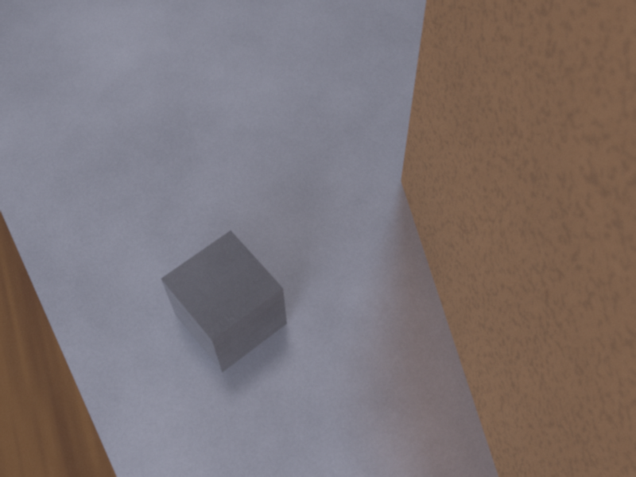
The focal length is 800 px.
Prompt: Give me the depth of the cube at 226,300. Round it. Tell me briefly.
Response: Maybe 22 cm.

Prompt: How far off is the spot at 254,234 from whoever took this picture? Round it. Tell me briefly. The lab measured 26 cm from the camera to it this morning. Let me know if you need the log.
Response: 26 cm from the camera.

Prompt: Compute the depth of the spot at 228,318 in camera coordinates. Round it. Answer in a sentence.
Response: That's 22 cm.

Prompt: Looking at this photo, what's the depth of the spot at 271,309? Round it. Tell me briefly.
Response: Depth: 23 cm.

